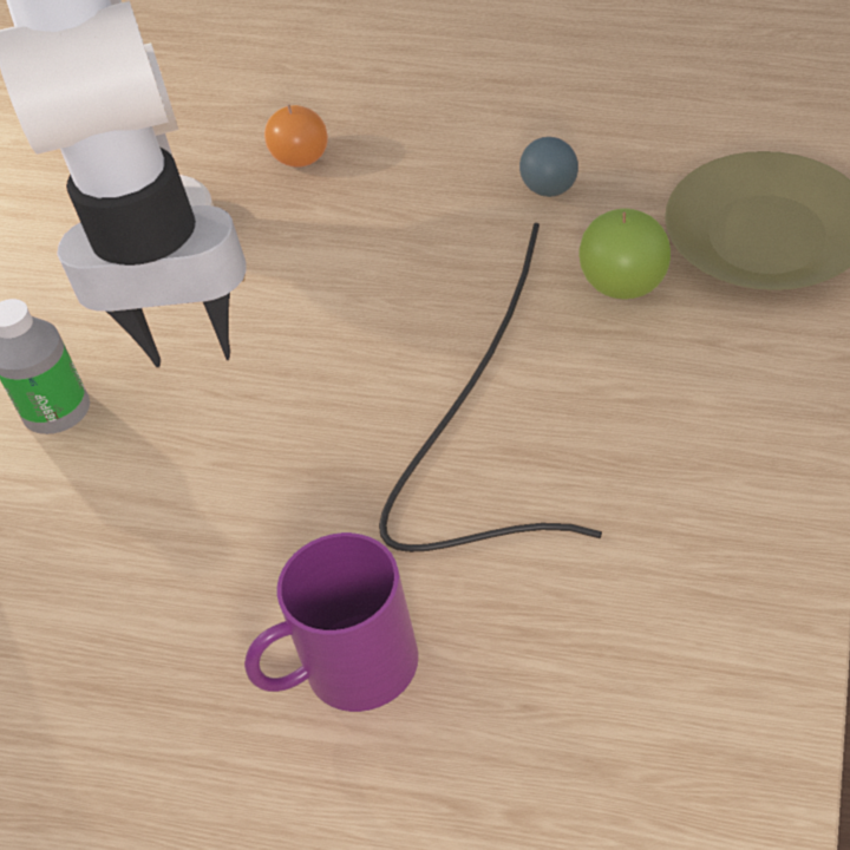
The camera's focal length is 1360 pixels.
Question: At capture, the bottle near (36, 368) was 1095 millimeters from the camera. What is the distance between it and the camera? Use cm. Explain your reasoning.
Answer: Distance = 109.5 cm (as stated)
So the depth is 109.5 cm.
